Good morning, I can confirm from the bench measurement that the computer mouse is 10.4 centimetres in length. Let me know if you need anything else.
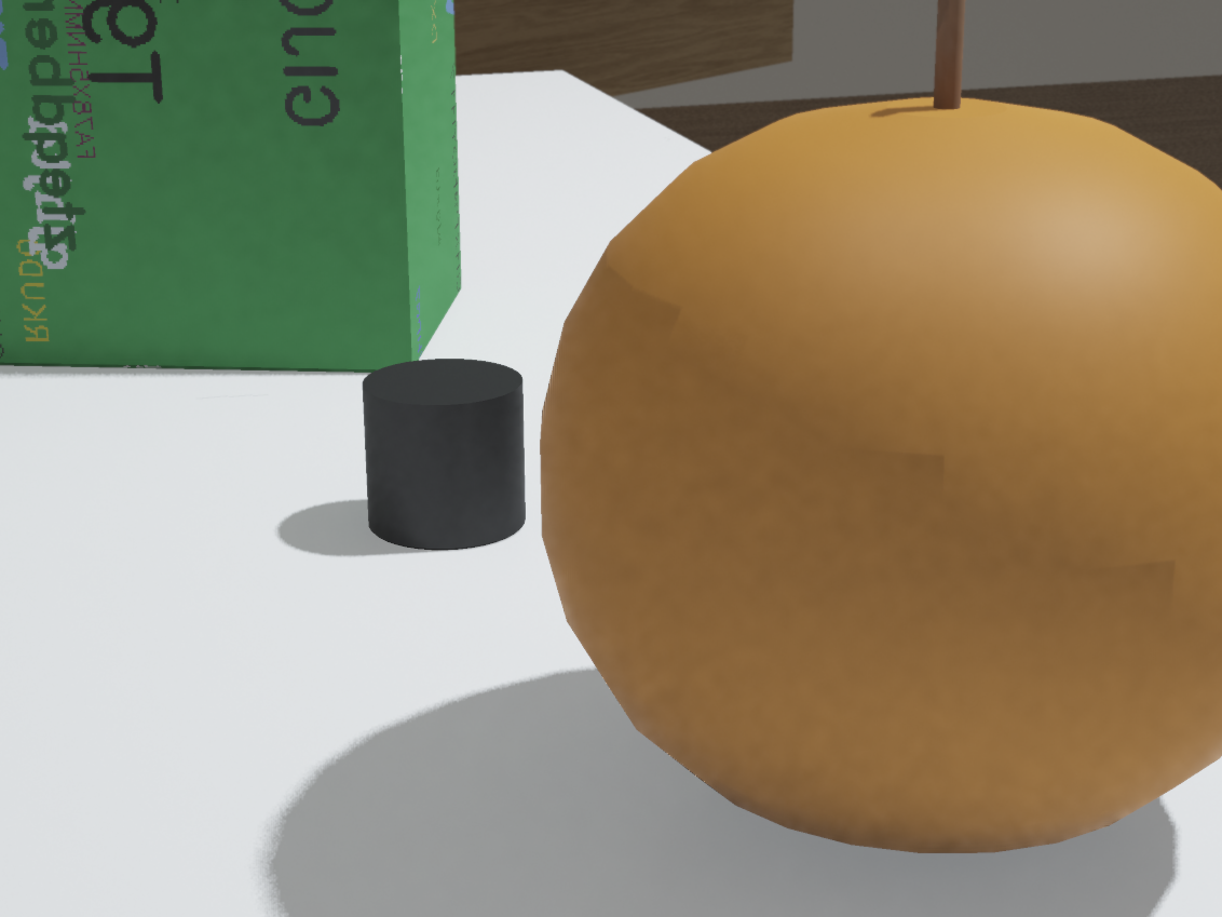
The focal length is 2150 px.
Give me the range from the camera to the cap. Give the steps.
Physical span ≈ 2.1 cm
Opposite edges: (365, 455), (524, 452)
Span in pixels = sqrt((524 - 365)^2 + (455 - 452)^2) = 159 px
Distance from the camera = focal length * physical span / span in pixels = 2150 * 2.1 / 159 = 28.4 cm
